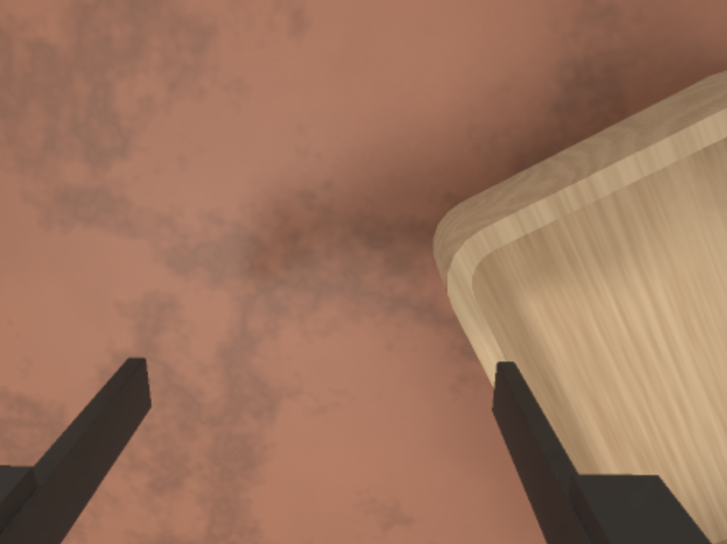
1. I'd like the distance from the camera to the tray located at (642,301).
0.211 meters
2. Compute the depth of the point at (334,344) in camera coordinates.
0.222 meters
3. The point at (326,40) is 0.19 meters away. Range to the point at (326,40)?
0.19 meters
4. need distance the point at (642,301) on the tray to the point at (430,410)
0.09 meters
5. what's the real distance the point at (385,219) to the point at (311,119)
0.044 meters
